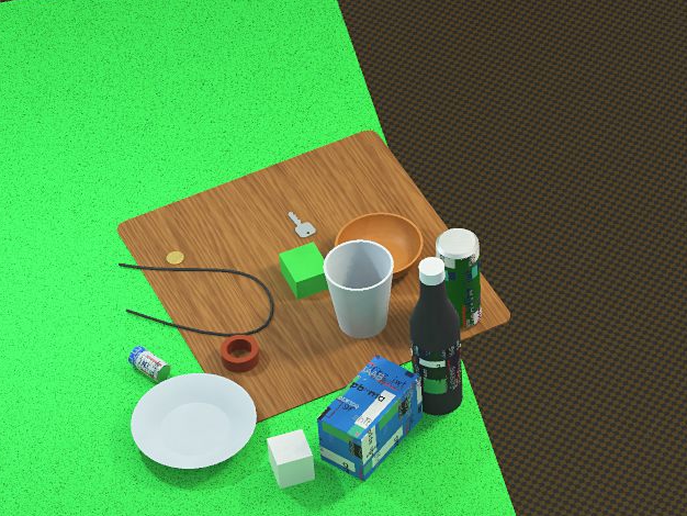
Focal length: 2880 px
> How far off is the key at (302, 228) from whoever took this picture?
around 374 cm
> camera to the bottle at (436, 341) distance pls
around 341 cm
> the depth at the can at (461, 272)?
around 353 cm
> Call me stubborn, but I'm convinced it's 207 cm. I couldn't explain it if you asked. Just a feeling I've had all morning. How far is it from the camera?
around 353 cm
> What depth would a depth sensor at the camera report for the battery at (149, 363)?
around 356 cm
